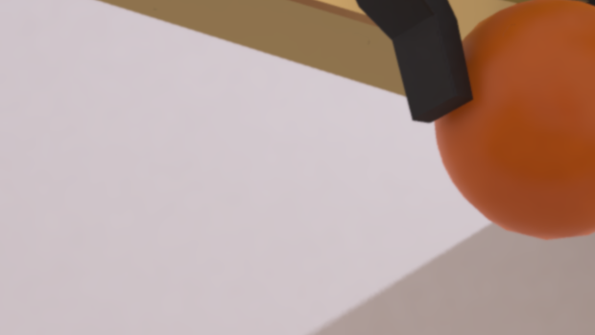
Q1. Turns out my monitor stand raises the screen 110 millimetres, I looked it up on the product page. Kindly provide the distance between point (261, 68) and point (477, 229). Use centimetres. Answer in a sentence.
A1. Measured in 3D, the distance from point (261, 68) to point (477, 229) is 30.3 cm.

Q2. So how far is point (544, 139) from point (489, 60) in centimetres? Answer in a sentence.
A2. The segment joining point (544, 139) and point (489, 60) has a length of 2.4 cm.

